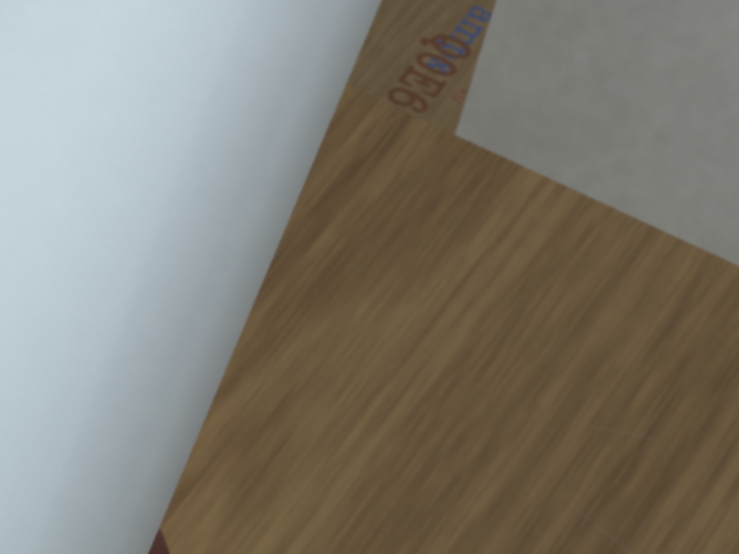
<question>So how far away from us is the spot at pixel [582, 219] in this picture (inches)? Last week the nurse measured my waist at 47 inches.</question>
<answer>55.6 inches</answer>
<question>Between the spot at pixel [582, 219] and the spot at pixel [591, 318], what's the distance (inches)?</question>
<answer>1.4 inches</answer>
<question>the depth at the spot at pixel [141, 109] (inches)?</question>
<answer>29.3 inches</answer>
